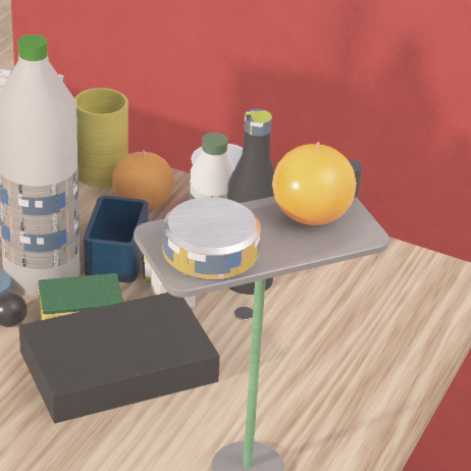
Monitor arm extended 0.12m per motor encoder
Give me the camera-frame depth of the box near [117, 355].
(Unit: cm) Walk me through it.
True size ~ 19.0 cm
Edge pixels: (32, 375), (204, 332)
Size in pixels = sqrt((204 - 32)**2 + (375 - 332)**2) = 177 px
Focal length ~ 1480 px
Depth = focal length * true size / size in pixels = 1480 * 19.0 / 177 = 158.9 cm
